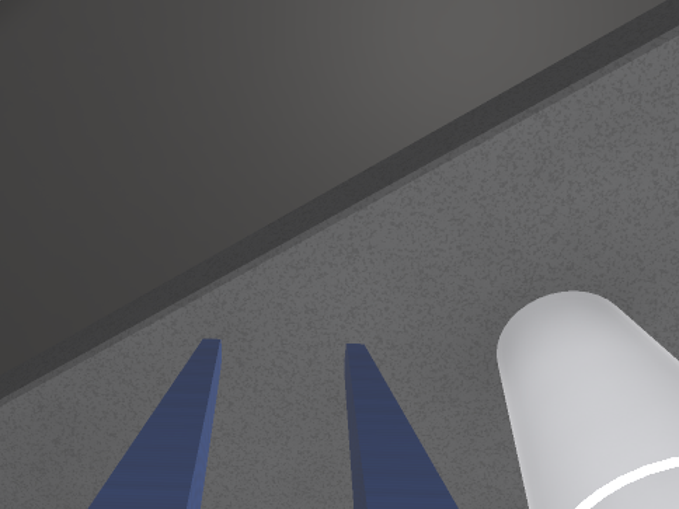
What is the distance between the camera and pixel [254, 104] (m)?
1.084
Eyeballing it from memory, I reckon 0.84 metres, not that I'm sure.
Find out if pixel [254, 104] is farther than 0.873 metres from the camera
yep
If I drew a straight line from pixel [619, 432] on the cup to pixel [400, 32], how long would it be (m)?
0.959
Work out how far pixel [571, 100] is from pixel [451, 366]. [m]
0.106
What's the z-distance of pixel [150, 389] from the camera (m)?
0.256
